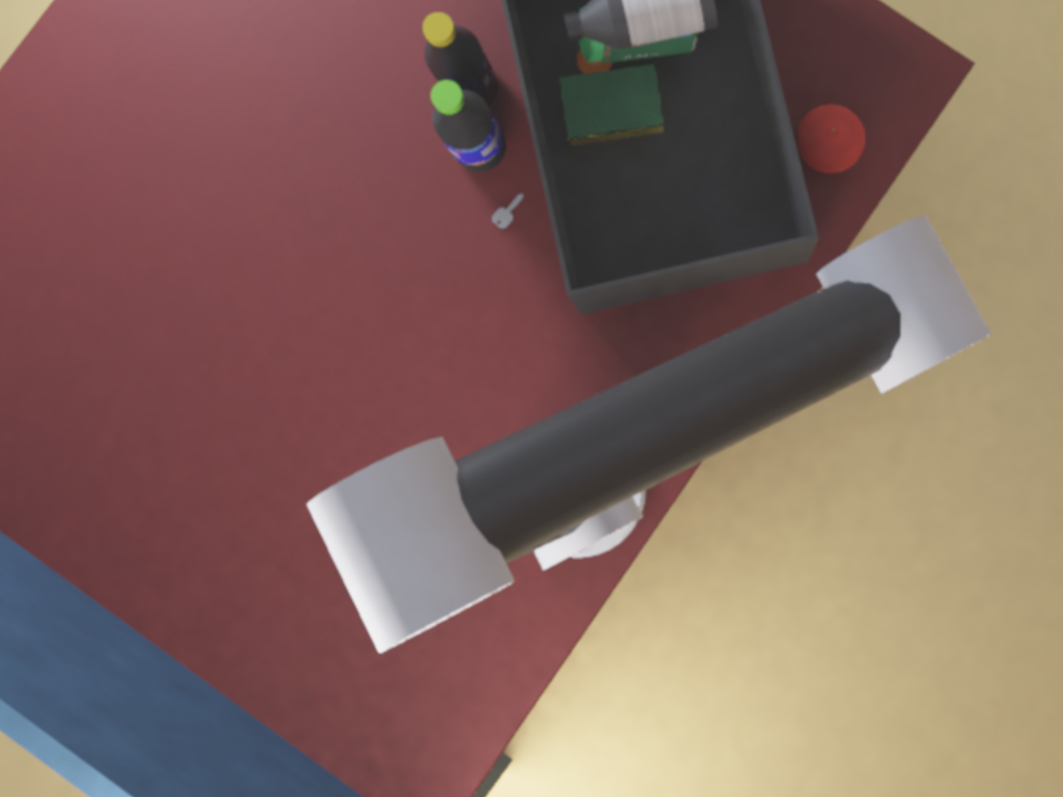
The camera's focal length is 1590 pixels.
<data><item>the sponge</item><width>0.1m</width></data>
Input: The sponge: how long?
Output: about 0.15m
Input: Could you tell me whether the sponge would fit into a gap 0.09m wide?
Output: no
